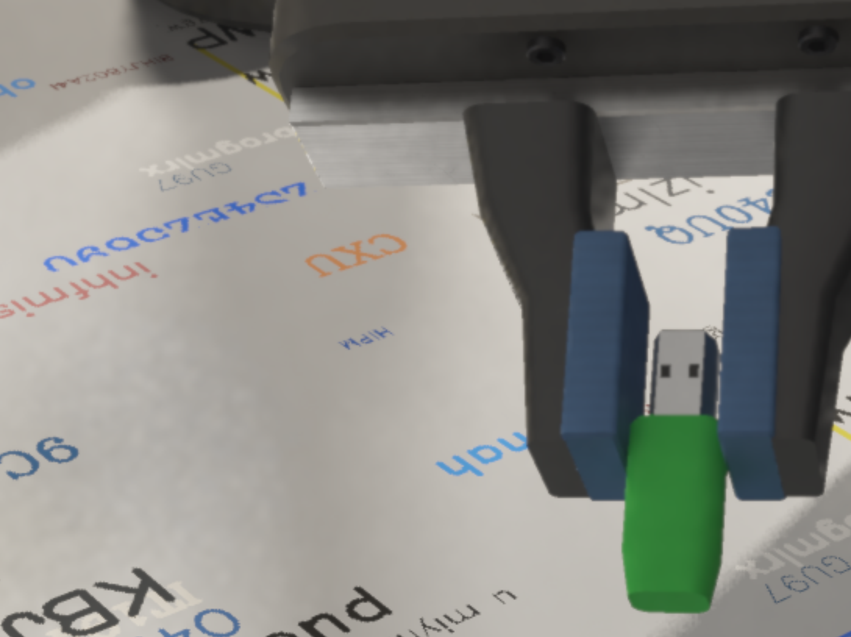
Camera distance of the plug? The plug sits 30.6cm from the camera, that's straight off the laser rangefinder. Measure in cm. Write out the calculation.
Depth ≈ 30.6 cm (as stated)
So the depth is 30.6 cm.
